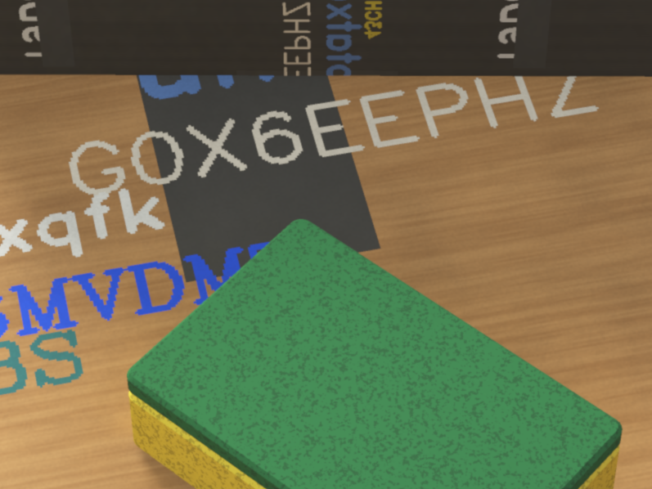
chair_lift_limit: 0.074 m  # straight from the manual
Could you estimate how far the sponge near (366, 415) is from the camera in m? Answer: The camera is 0.553 m from the sponge near (366, 415).
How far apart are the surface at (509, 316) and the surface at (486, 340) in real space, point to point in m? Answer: Around 0.041 m, point to point.
